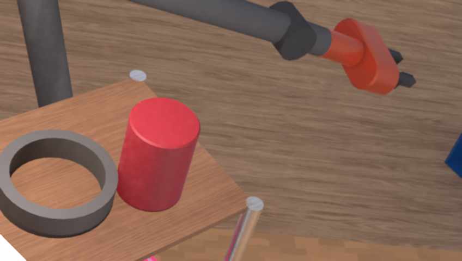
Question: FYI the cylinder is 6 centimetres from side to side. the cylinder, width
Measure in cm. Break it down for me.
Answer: Real span ~ 6.0 cm, as given
There's nothing to calculate: the width is 6.0 cm.
